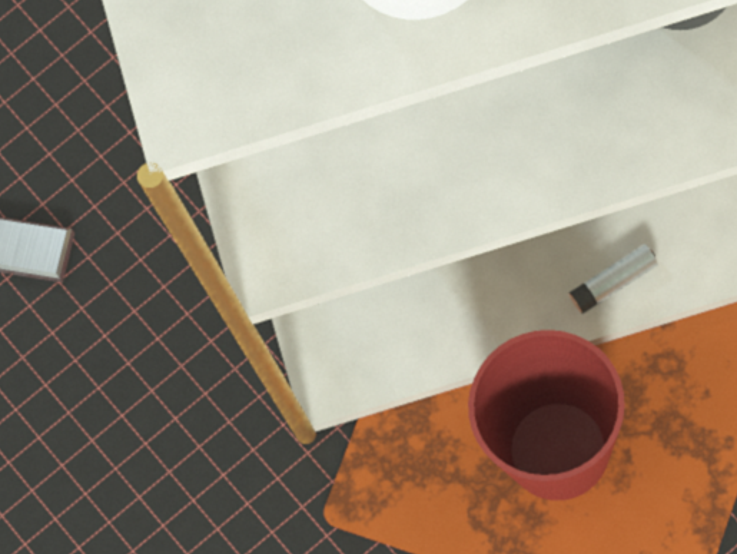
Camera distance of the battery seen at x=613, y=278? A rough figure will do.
151 cm
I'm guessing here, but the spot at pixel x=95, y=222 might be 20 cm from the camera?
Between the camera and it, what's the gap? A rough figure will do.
159 cm
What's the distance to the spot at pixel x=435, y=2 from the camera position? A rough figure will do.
112 cm
